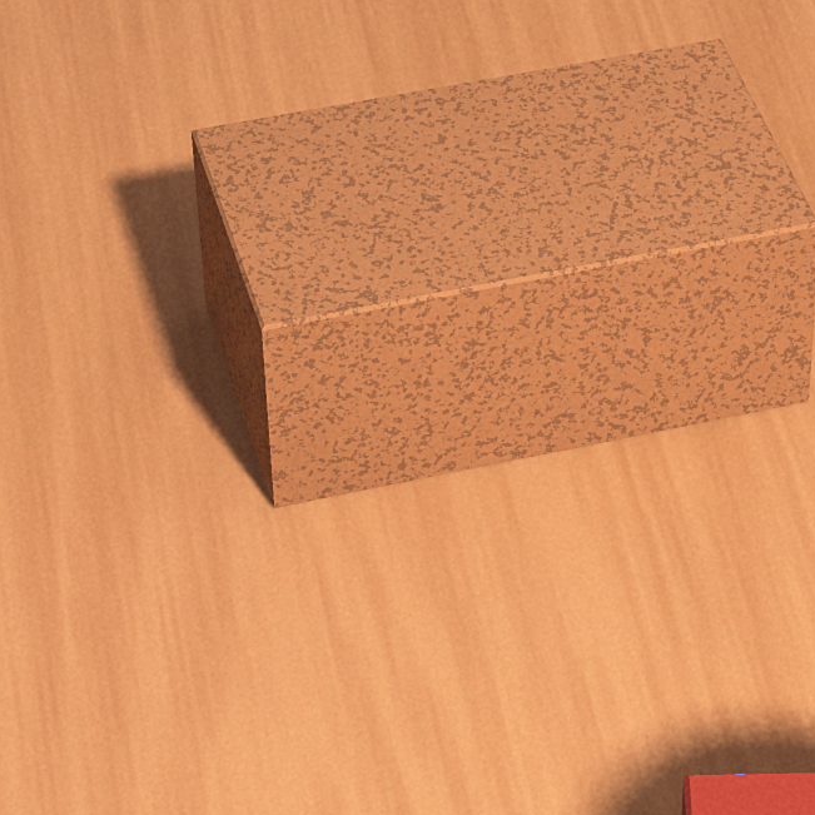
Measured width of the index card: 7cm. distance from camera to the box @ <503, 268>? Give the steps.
True size ~ 8.5 cm
Opposite edges: (476, 81), (549, 452)
Size in pixels = sqrt((549 - 476)**2 + (452 - 81)**2) = 378 px
Focal length ~ 3680 px
Depth = focal length * true size / size in pixels = 3680 * 8.5 / 378 = 82.8 cm
